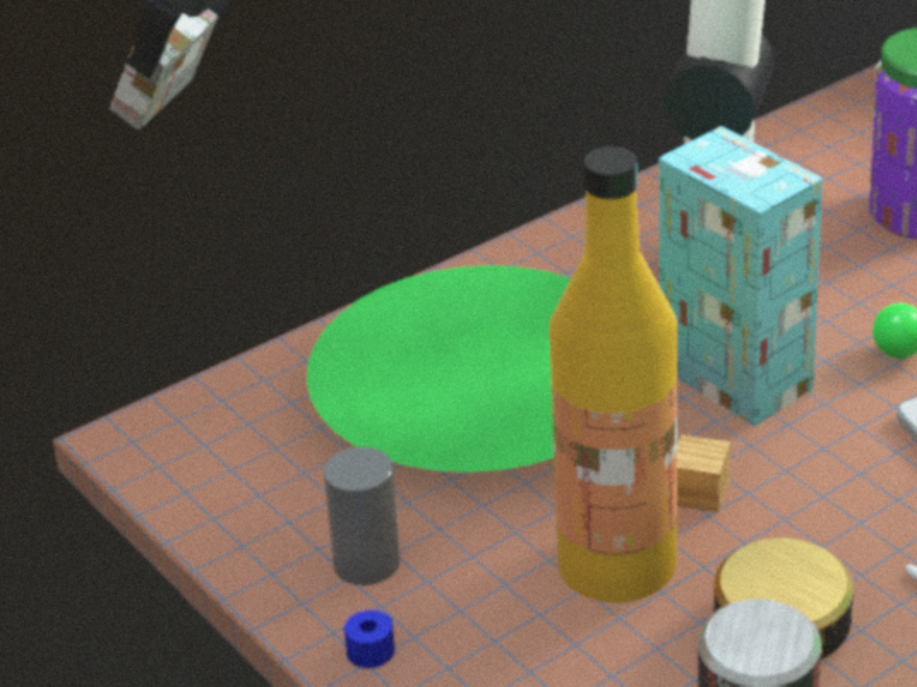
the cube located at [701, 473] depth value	1.44 meters
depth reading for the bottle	1.3 meters
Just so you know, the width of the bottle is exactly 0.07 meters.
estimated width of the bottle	0.07 meters
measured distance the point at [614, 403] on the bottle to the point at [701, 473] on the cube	0.15 meters
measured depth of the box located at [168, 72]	1.59 meters
